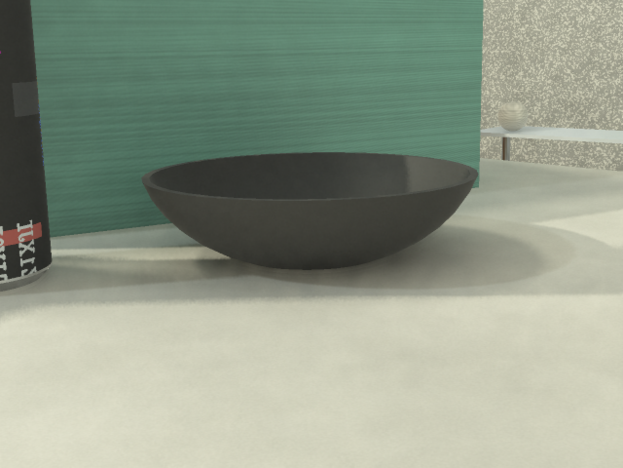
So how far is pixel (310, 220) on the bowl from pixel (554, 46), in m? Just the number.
2.663
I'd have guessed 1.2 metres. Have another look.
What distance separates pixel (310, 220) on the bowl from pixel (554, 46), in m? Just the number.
2.663
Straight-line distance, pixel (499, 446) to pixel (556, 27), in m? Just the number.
2.764
